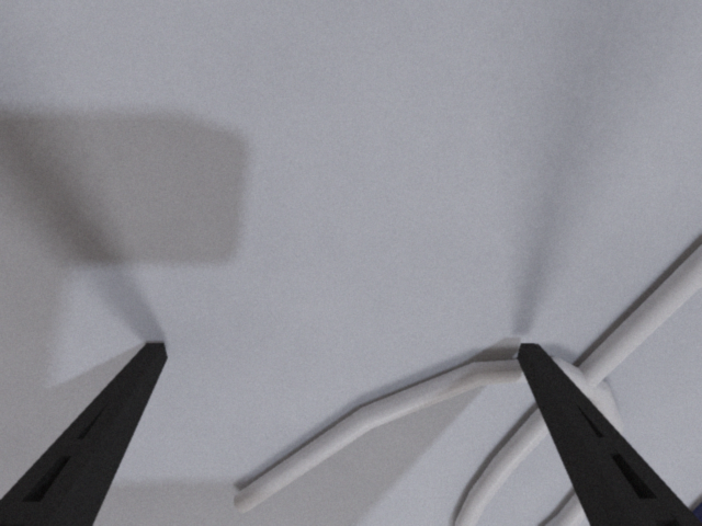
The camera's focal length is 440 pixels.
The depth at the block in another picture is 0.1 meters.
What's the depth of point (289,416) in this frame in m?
0.113
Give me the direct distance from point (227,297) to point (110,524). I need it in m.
0.089
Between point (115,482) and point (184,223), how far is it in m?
0.083
